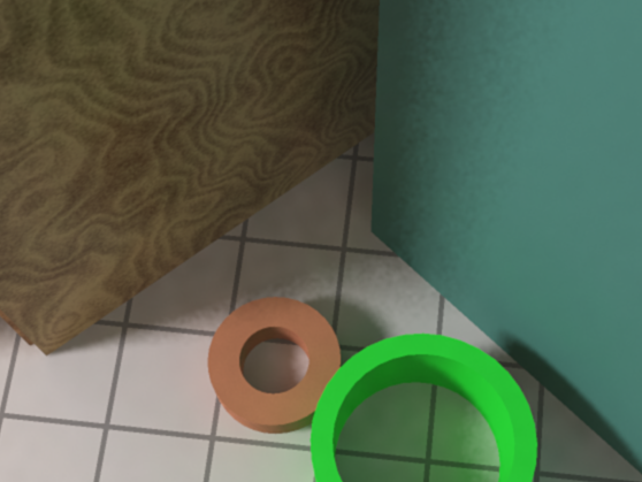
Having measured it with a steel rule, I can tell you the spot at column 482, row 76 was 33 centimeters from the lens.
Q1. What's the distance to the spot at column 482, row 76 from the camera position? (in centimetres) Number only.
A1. 33

